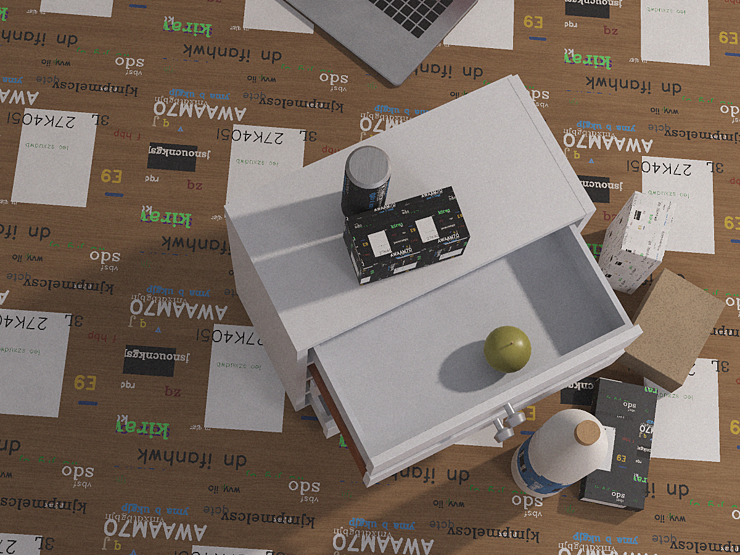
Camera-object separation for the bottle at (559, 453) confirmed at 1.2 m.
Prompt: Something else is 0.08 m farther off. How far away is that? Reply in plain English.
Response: That comes to 1.28 m.

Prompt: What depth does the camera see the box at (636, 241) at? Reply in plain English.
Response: Depth: 1.34 m.

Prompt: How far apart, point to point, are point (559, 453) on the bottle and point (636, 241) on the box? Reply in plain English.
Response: It comes to 0.27 m.

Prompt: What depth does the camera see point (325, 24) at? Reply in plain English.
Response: The camera is 1.52 m from point (325, 24).

